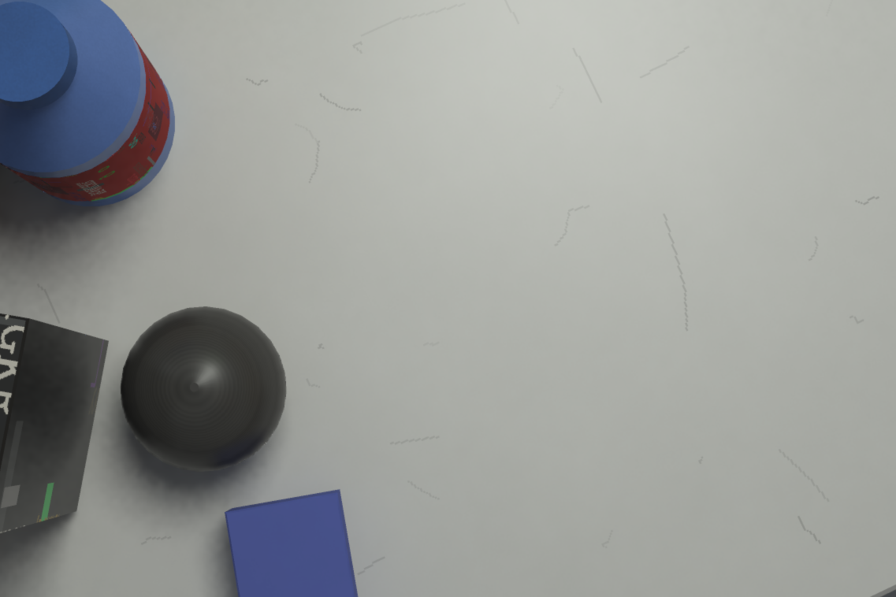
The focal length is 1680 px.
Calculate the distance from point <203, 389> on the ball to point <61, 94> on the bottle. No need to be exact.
11 cm

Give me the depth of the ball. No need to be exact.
55 cm

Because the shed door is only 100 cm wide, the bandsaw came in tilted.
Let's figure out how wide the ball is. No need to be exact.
6 cm

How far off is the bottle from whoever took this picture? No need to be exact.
50 cm

